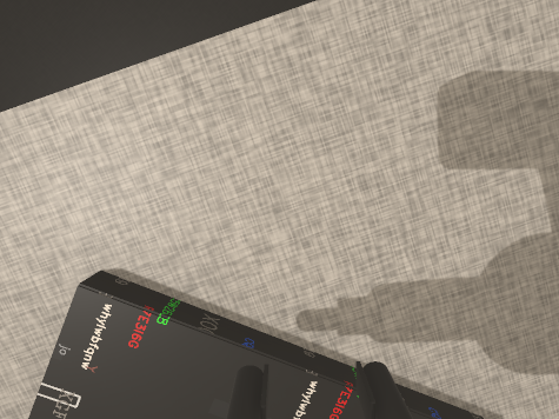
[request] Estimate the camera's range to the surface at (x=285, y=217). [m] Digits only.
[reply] 0.186
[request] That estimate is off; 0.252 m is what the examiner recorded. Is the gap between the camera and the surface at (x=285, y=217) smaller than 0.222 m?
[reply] No.
